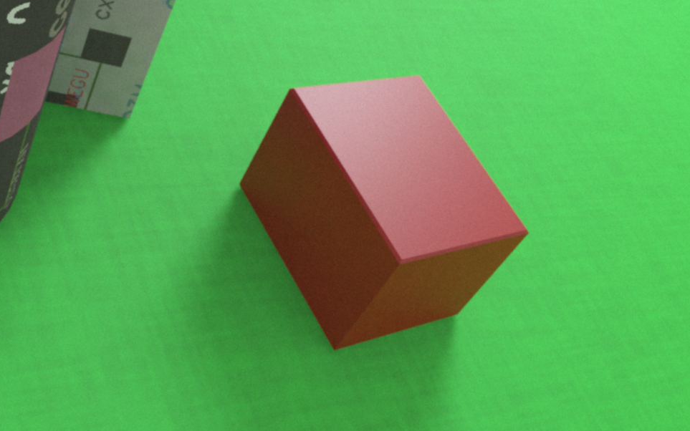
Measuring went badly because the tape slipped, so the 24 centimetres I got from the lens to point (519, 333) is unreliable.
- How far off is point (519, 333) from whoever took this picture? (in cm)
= 33.2
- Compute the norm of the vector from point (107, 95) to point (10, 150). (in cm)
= 6.9
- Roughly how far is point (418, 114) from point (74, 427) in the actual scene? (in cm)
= 13.1
